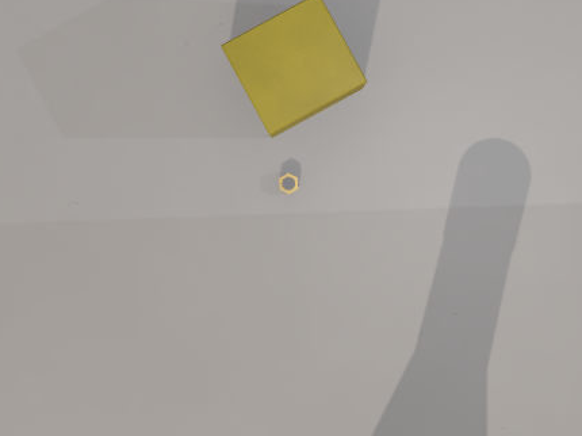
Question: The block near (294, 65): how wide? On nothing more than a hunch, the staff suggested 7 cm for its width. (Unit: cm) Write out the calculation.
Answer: Distance from the camera ≈ 57.3 cm
Edge pixels: (246, 91), (343, 38)
Apparent size = sqrt((343 - 246)^2 + (91 - 38)^2) = 111 px
Focal length ≈ 1210 px
True size = distance from the camera * apparent size / focal length = 57.3 * 111 / 1210 = 5.3 cm
